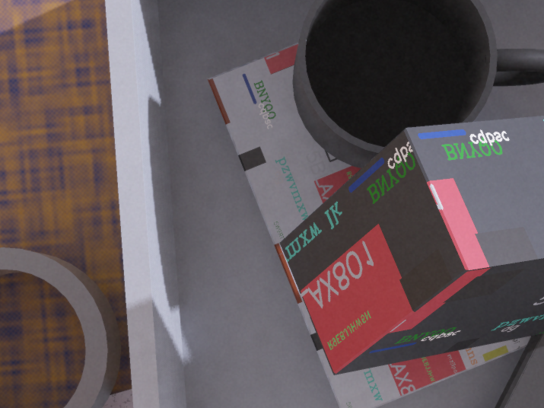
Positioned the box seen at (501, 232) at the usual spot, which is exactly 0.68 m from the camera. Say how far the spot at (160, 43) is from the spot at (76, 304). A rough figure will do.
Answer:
about 0.14 m
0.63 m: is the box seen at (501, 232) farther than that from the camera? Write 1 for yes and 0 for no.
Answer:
1
